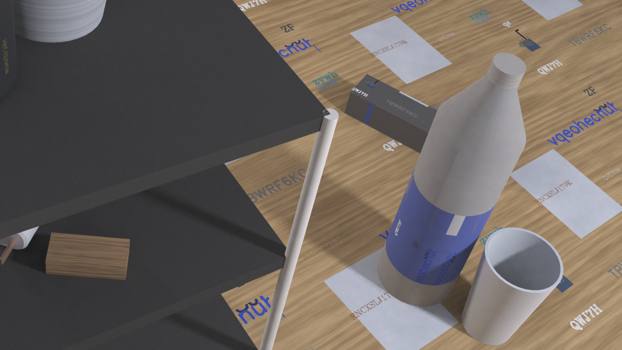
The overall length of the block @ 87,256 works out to 5.1cm.
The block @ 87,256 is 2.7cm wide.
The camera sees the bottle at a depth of 85cm.
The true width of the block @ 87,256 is 2.7cm.
